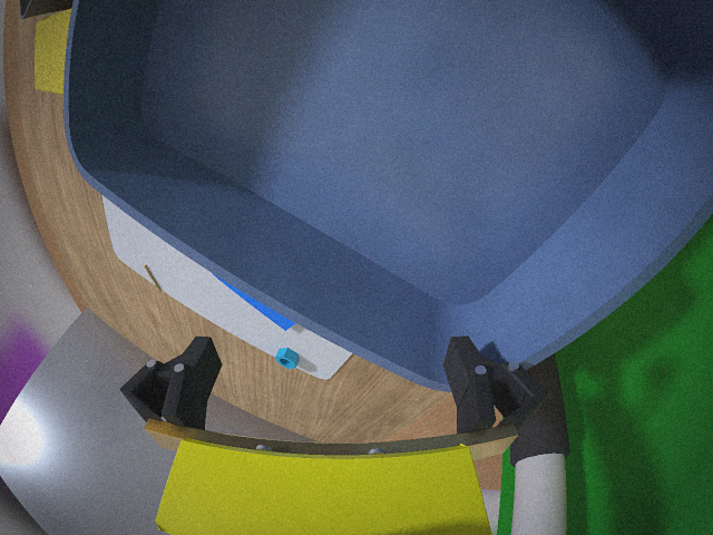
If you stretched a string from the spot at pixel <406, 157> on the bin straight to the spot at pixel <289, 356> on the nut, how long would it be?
It comes to 198 millimeters.
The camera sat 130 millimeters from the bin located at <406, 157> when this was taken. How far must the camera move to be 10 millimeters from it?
It works out to 120 millimeters.
